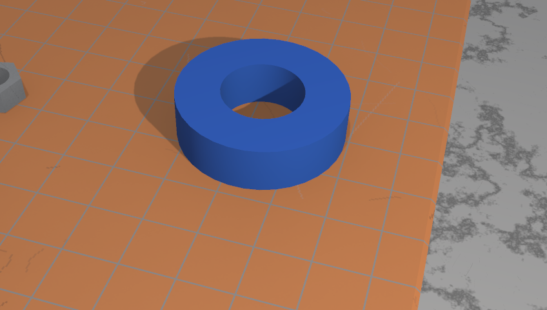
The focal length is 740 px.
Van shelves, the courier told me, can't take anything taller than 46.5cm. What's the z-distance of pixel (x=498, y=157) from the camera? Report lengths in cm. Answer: About 148cm.
